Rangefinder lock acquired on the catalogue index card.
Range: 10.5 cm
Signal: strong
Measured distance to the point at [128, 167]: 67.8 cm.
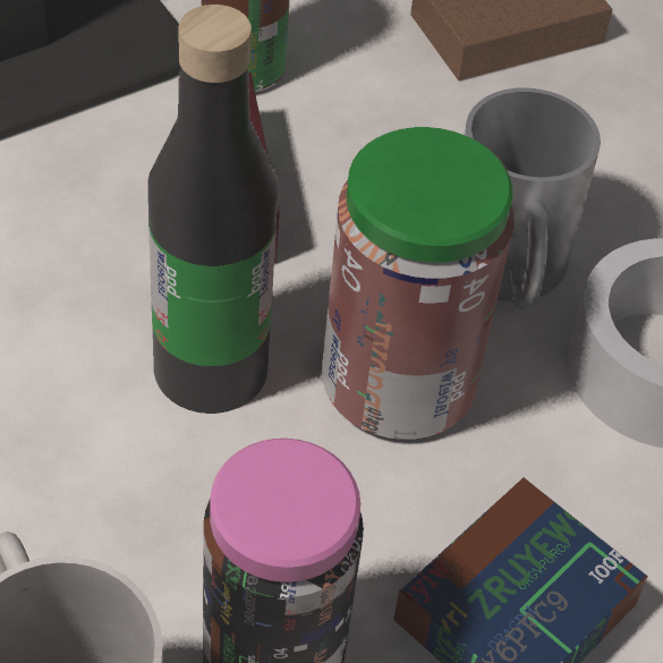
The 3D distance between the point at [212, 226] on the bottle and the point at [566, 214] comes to 16.2 cm.
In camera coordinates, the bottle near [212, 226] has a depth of 51.6 cm.
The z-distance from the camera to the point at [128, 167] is 67.8 cm.
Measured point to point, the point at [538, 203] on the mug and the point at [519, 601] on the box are 15.4 cm apart.
